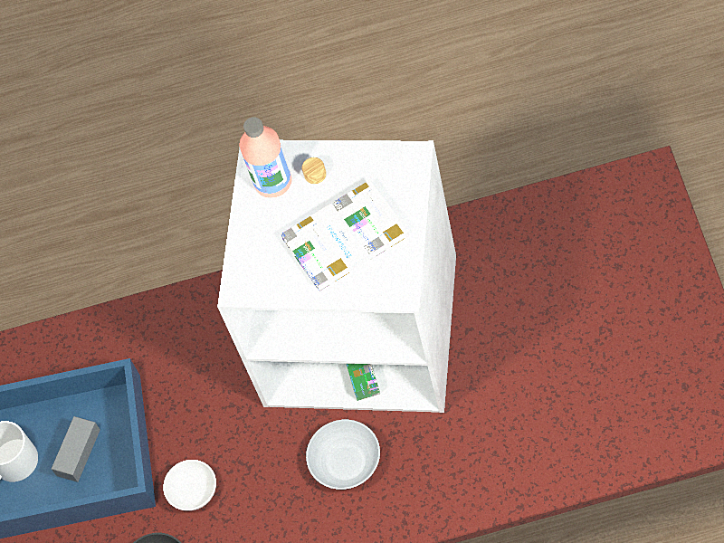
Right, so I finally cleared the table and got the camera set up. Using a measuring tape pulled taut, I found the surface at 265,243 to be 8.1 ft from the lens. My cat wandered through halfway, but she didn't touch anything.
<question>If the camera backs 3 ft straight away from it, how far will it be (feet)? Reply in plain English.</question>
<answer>That would be 11.1 ft.</answer>
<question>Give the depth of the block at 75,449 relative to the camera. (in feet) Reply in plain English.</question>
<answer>8.9 ft from the camera.</answer>
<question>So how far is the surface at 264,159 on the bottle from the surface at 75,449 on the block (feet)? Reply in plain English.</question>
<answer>1.8 ft</answer>
